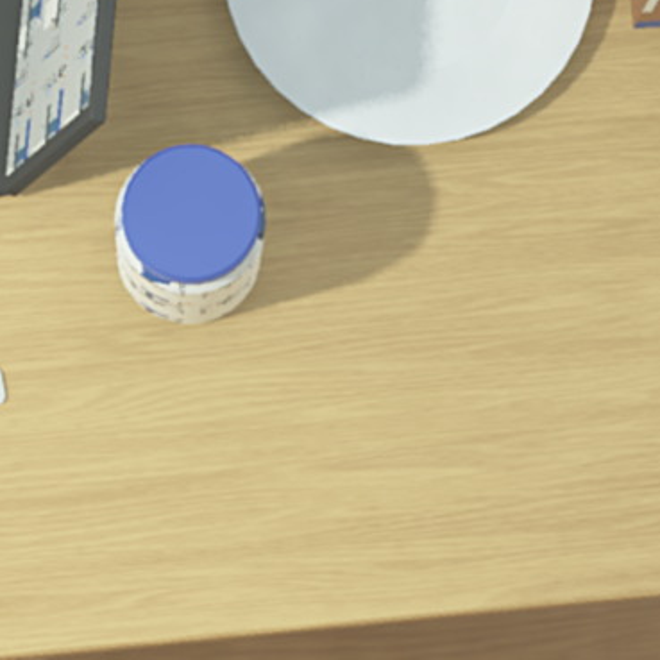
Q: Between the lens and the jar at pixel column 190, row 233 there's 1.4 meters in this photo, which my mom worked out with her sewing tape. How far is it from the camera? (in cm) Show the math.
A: Depth = 140.0 cm, as given
Answer: 140.0 cm
